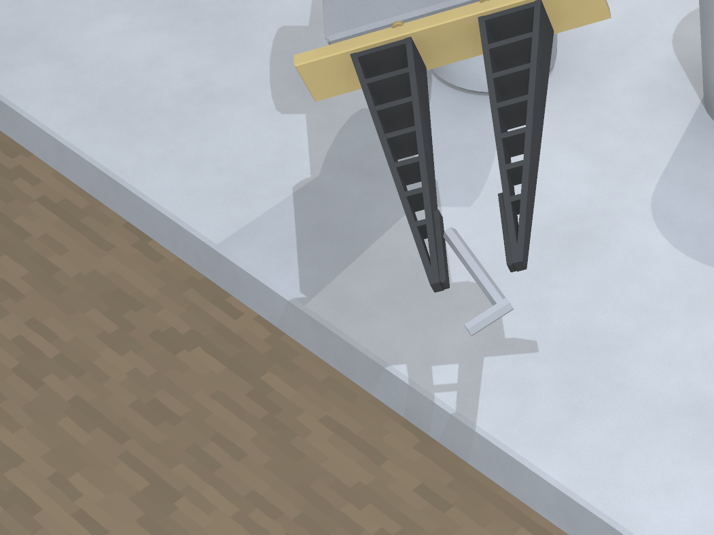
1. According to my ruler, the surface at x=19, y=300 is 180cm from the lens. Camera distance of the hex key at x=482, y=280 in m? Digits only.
0.589
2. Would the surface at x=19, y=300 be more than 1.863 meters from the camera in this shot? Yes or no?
No.
